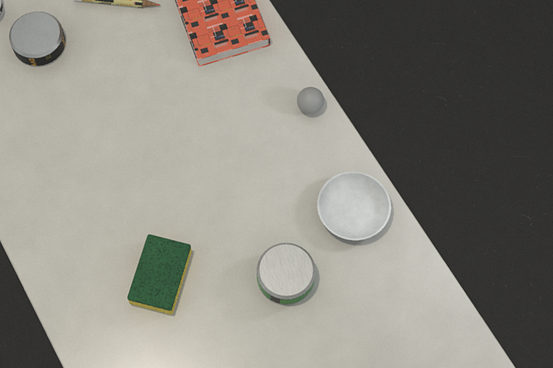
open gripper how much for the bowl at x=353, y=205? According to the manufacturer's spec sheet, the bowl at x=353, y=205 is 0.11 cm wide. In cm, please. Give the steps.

0.11 cm can't be right, so I'll go by the picture.
Depth ≈ 155.9 cm
Endpoints: (317, 205), (390, 205)
Apparent span = 390 - 317 = 73 px
Focal length ≈ 1040 px
Physical span = depth * apparent span / focal length = 155.9 * 73 / 1040 = 10.9 cm
